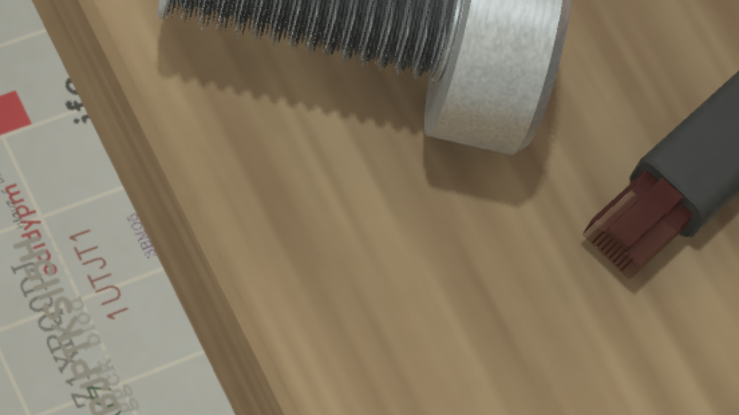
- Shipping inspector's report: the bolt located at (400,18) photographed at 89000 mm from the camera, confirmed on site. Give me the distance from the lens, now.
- About 492 mm, going by the photo. Is 89000 mm a typo?
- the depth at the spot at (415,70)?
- 502 mm
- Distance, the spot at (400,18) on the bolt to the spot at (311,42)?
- 17 mm
